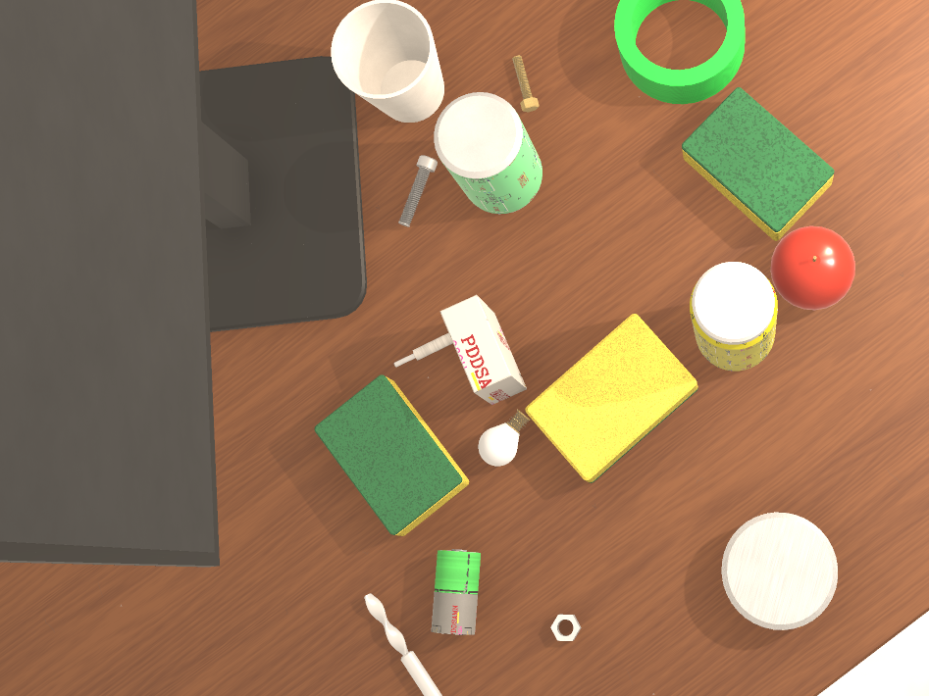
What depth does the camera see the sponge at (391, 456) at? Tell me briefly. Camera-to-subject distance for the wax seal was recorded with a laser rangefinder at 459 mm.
The distance between the lens and the sponge at (391, 456) is 1193 mm.
